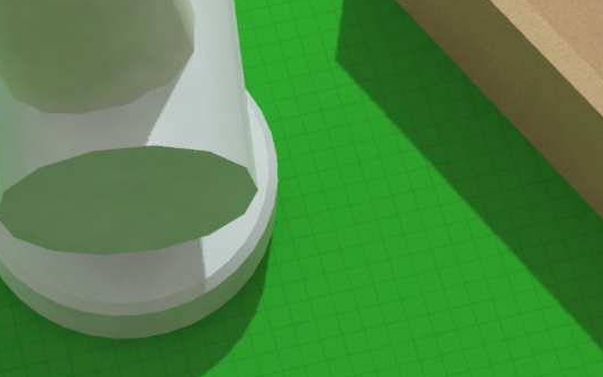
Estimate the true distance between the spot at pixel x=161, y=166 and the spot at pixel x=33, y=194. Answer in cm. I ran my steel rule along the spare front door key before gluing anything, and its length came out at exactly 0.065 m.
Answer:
5 cm
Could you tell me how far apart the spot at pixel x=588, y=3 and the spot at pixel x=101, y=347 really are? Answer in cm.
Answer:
27.4 cm
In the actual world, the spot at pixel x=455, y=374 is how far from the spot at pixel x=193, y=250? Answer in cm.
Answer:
12.3 cm
